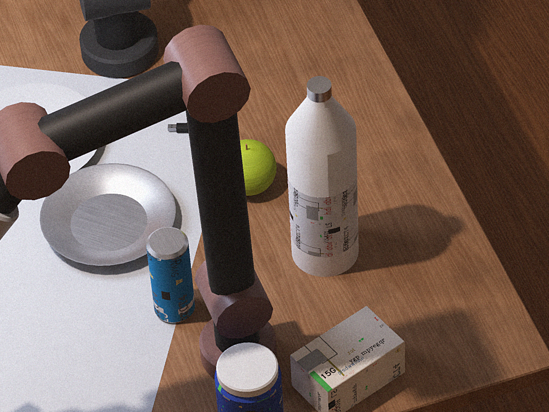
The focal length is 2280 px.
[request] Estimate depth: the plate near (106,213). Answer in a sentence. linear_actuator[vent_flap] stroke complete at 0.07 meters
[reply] Along the camera's viewing axis, the plate near (106,213) is 3.06 meters out.
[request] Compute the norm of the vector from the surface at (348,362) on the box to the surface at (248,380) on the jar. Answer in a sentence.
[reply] The 3D distance between the surface at (348,362) on the box and the surface at (248,380) on the jar comes to 0.15 meters.
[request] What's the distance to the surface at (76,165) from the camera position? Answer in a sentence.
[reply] Seen from the camera, the surface at (76,165) lies at a depth of 3.1 meters.
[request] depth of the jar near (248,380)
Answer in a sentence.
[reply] Measured from the camera, the jar near (248,380) is 2.71 meters away.
